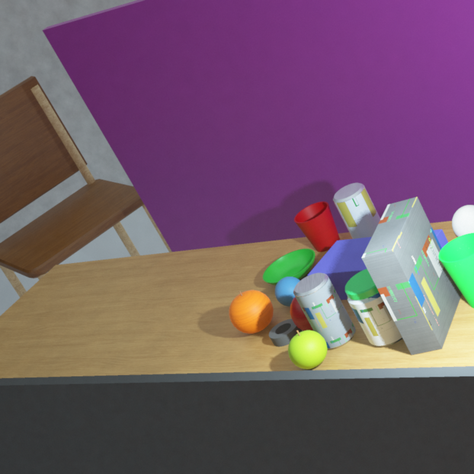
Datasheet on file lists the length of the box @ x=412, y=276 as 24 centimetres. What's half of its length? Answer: 12 centimetres
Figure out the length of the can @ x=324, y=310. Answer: About 14 centimetres
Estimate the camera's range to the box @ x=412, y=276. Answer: About 214 centimetres
